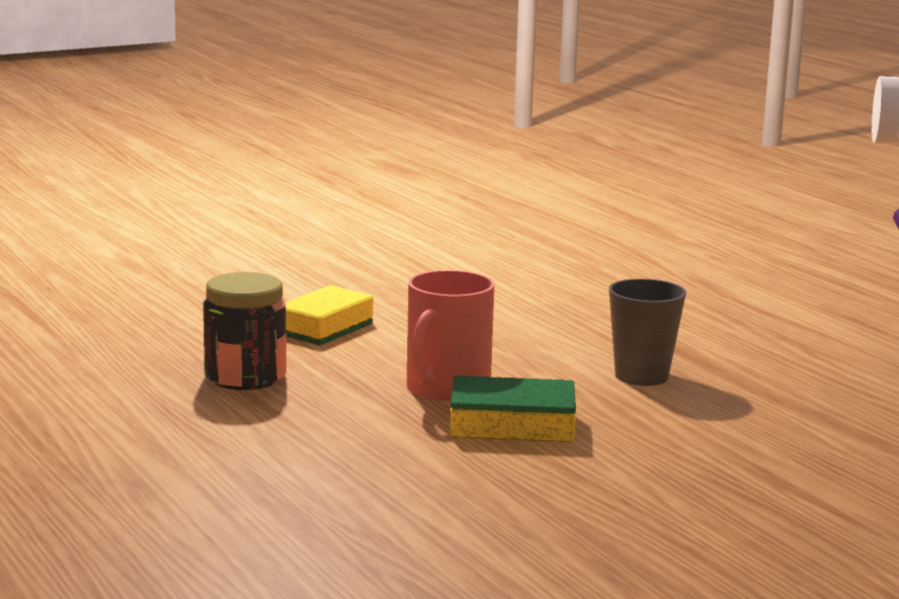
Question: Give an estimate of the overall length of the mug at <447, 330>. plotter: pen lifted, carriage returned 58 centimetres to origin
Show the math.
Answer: Distance from the camera ≈ 167.0 cm
Endpoints: (448, 400), (451, 270)
Apparent size = √((451 - 448)² + (400 - 270)²) = 130 px
Focal length ≈ 1780 px
Real size = distance from the camera · apparent size / focal length = 167.0 · 130 / 1780 = 12.2 cm
